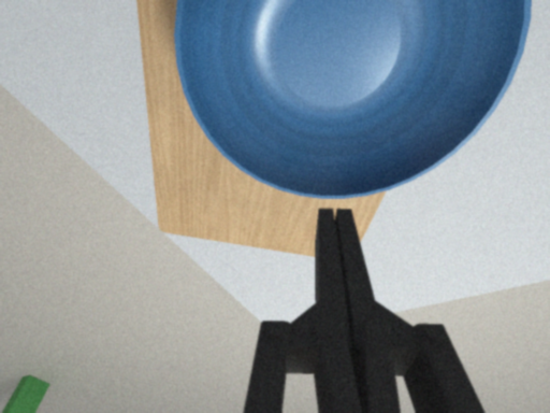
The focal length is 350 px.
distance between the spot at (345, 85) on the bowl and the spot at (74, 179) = 45.7 inches
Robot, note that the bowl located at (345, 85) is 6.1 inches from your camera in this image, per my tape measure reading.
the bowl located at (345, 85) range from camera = 6.1 inches
